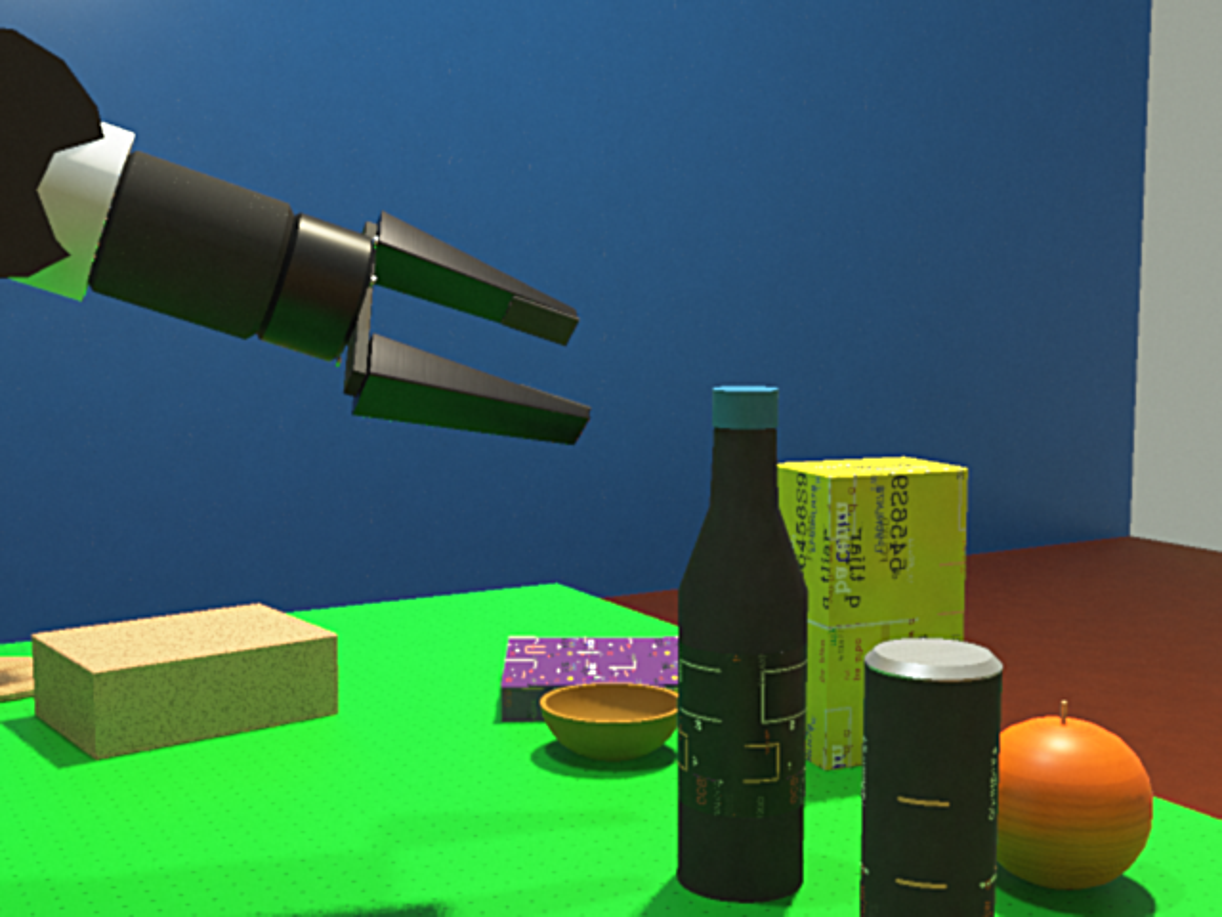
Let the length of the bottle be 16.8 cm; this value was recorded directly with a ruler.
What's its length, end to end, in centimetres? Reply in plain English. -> The longest visible dimension of the bottle is 16.8 centimeters.
